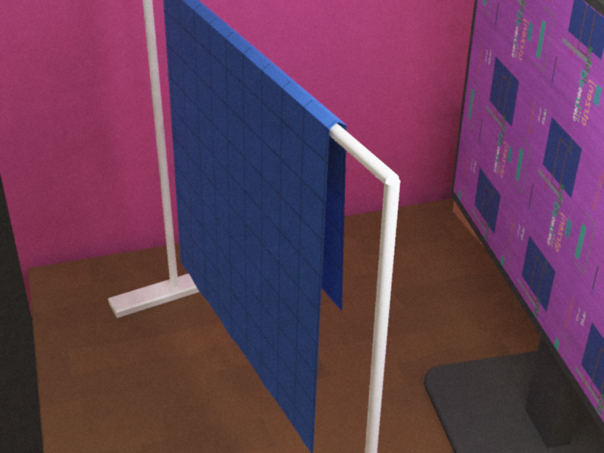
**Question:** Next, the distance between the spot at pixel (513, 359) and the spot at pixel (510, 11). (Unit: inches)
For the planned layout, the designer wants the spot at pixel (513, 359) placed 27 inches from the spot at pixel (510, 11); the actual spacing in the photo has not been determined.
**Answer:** about 15.3 inches

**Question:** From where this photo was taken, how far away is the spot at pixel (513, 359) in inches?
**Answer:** about 39.7 inches

